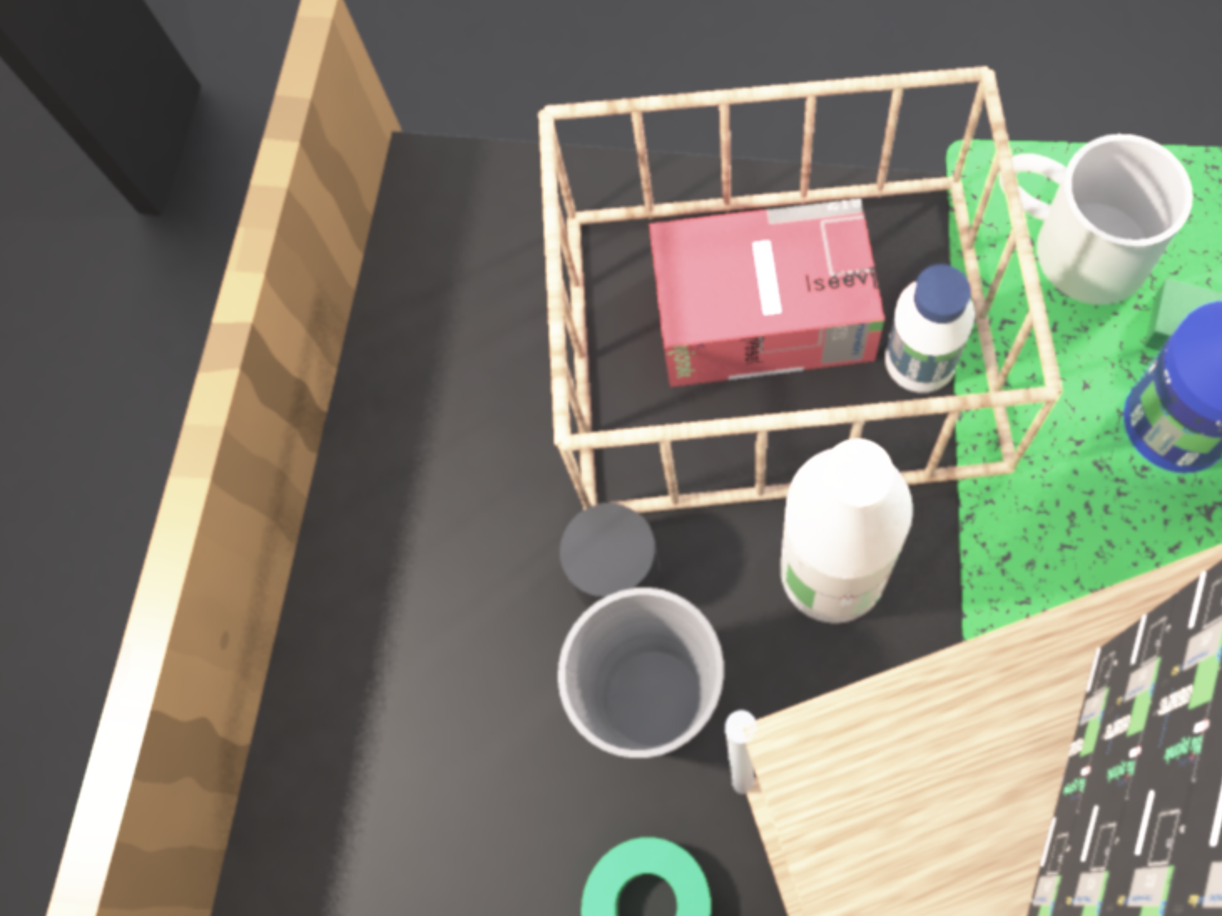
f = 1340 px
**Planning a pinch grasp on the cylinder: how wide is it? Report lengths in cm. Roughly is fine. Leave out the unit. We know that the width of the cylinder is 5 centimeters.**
5

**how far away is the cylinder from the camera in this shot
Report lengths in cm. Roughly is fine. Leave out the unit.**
72

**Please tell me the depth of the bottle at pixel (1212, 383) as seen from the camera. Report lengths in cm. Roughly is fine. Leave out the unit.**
70

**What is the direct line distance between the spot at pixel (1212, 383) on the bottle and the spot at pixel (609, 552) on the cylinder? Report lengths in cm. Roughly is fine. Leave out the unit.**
33

